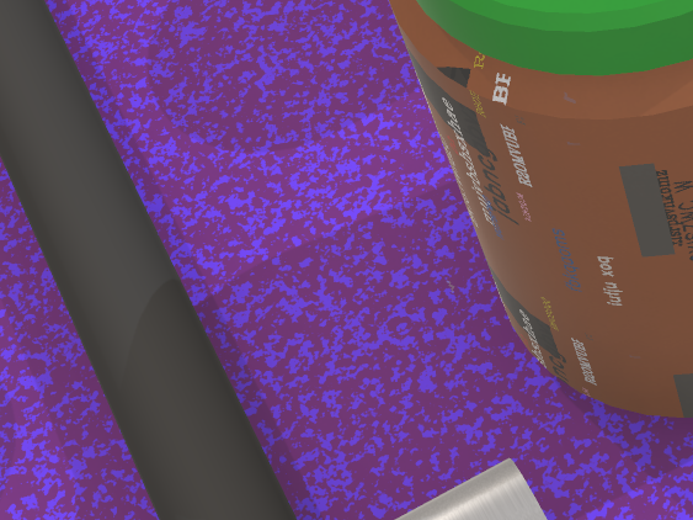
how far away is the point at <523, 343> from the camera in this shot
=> That's 426 millimetres.
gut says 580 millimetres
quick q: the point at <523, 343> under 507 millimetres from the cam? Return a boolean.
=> true
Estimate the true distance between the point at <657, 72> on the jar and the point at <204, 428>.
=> Straight line: 135 millimetres.
